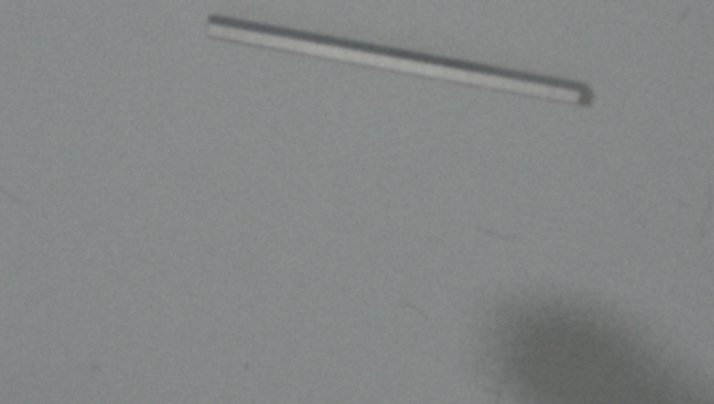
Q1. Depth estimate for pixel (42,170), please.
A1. 0.178 m.

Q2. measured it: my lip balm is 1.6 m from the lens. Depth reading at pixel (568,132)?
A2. 0.173 m.

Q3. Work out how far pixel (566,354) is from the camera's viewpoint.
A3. 0.197 m.

